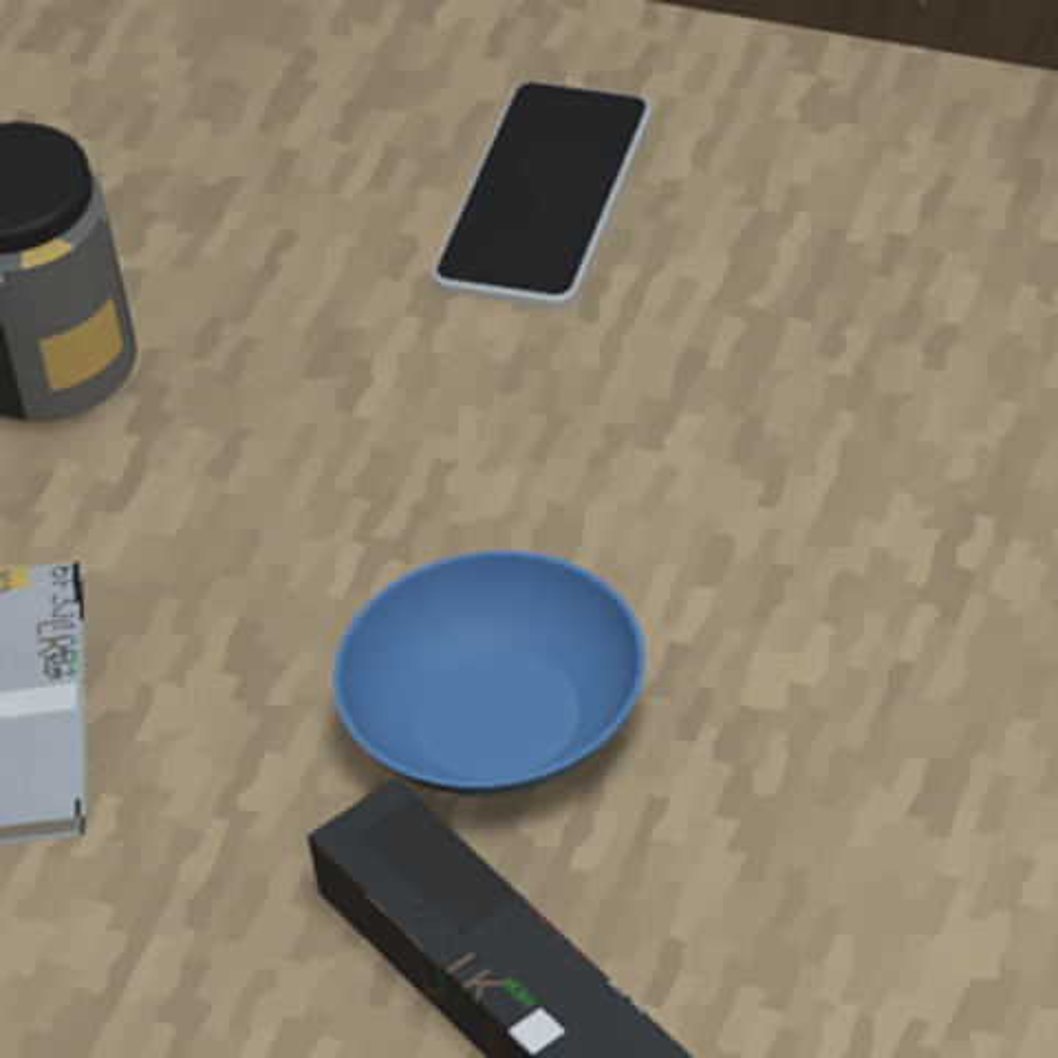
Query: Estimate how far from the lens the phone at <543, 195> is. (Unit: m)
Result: 2.08 meters.
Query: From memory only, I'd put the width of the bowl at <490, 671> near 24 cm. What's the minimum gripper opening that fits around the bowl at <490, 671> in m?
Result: 0.13 meters.
